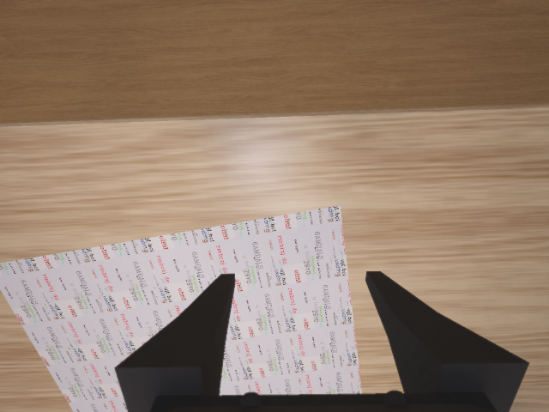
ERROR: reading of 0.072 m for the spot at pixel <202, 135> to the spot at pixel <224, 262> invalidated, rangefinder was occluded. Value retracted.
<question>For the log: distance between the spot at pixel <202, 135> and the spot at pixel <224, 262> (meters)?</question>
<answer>0.103 meters</answer>
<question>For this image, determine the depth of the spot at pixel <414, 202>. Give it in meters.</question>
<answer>0.222 meters</answer>
